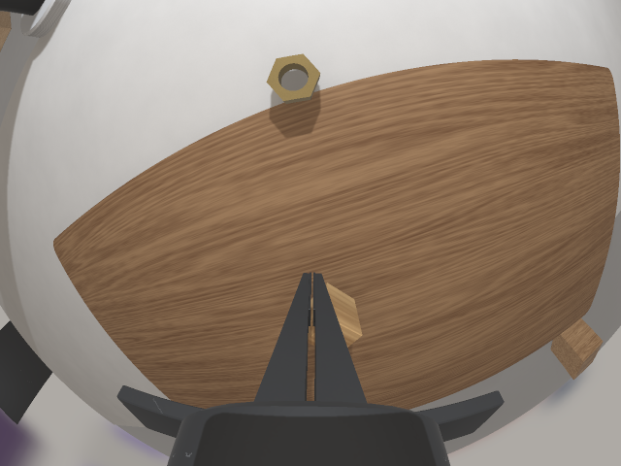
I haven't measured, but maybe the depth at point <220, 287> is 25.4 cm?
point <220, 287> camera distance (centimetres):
18.4
